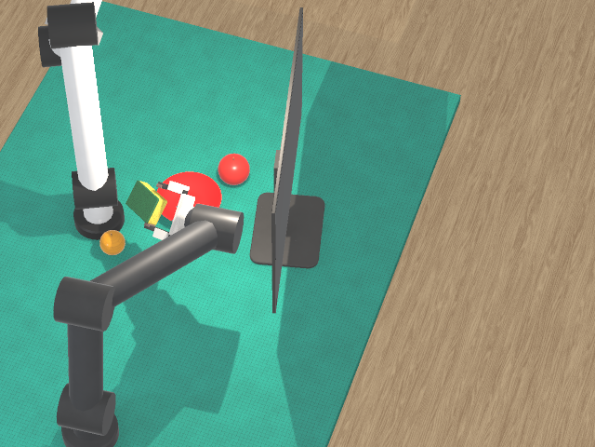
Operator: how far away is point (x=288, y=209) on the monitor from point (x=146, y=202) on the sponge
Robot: 0.35 m.
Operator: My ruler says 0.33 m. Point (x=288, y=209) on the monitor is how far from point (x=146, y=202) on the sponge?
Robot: 0.33 m.
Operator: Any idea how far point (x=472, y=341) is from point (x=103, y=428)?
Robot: 1.39 m.
